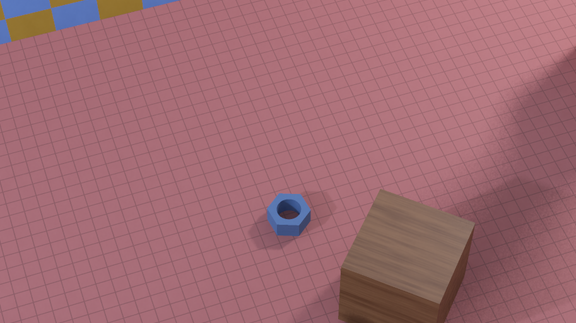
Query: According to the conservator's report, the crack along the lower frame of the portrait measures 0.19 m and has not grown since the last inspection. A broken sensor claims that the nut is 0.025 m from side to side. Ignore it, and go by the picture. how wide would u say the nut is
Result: ~0.029 m
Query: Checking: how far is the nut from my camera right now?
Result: ~0.87 m
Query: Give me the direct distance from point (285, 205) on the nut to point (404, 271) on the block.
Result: ~0.129 m
